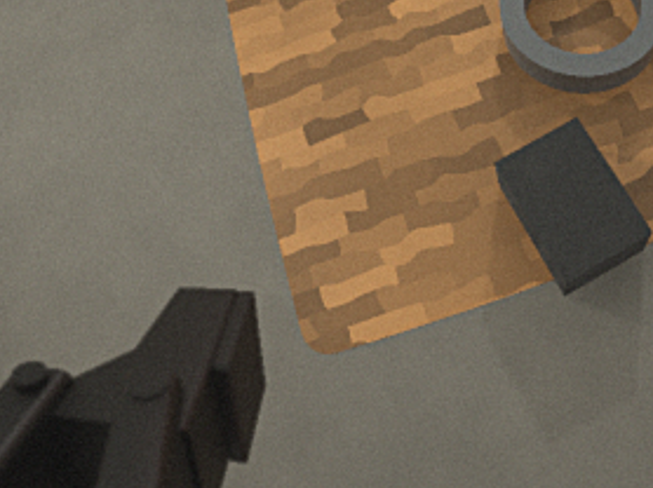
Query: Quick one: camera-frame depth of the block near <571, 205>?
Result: 37.2 centimeters
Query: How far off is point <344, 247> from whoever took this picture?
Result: 44.8 centimeters
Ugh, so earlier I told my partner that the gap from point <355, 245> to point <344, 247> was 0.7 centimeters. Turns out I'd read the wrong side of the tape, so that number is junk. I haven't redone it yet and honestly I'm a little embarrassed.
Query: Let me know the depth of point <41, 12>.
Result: 58.3 centimeters
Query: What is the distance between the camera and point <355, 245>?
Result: 44.6 centimeters
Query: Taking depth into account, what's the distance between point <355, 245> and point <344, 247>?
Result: 0.8 centimeters
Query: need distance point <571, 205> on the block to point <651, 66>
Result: 12.6 centimeters
